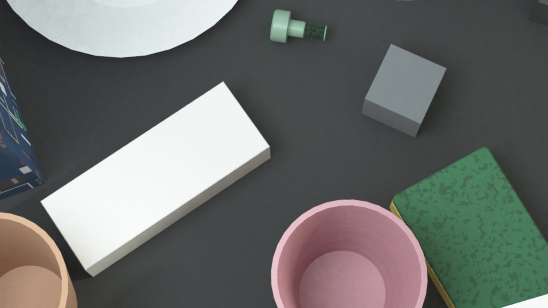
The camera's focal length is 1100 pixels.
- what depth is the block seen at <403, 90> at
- About 62.6 cm.
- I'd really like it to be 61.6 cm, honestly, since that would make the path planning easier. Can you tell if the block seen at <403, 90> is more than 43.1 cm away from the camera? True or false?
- true
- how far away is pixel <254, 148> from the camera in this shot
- I'd estimate 62 cm.
